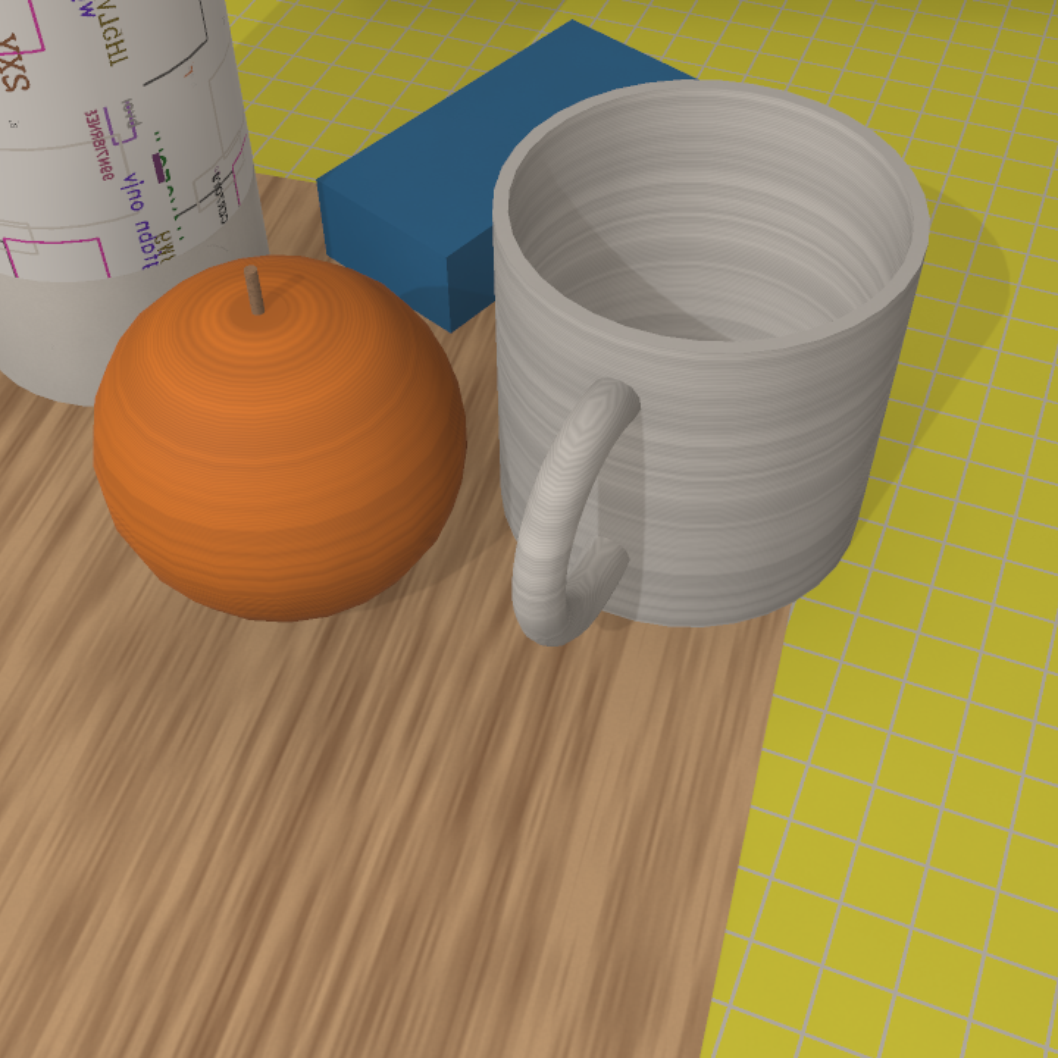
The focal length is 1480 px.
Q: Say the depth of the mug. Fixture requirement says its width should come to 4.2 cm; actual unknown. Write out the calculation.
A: True span ≈ 7.9 cm
Endpoints: (497, 366), (898, 354)
Apparent span = sqrt((898 - 497)^2 + (366 - 354)^2) = 401 px
Distance from the camera = focal length * true span / apparent span = 1480 * 7.9 / 401 = 29.2 cm
